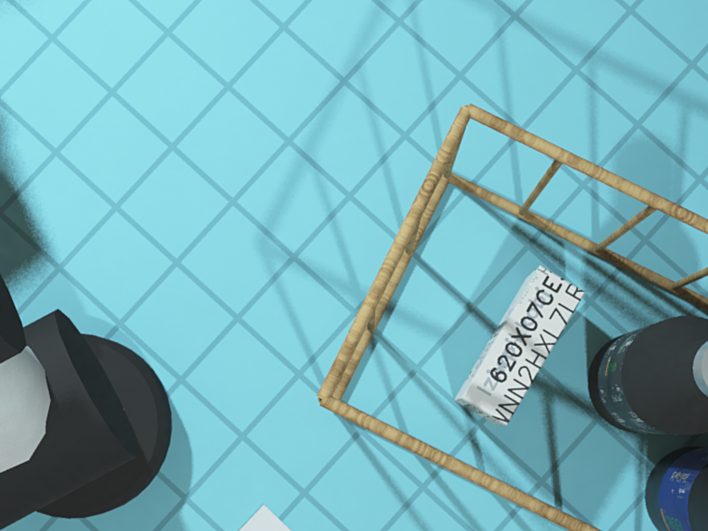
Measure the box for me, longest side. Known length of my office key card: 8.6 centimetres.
~8.8 centimetres

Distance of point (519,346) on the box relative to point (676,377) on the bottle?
~12.7 centimetres

